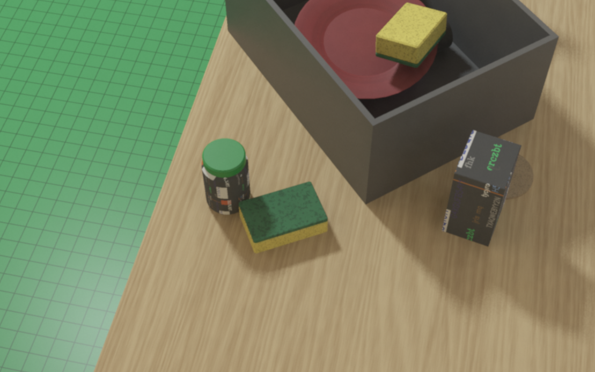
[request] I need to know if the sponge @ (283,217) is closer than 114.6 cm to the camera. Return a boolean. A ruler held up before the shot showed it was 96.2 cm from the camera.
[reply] True
